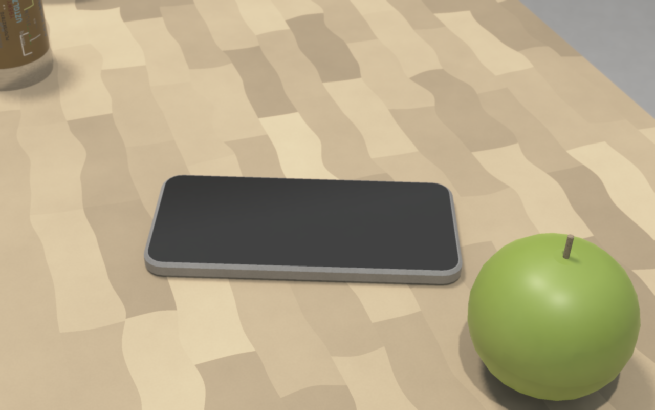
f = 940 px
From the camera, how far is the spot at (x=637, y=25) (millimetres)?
2094 millimetres

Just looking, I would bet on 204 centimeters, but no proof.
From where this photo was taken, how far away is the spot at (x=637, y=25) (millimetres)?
2094 millimetres

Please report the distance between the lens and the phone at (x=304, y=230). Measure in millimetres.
453 millimetres

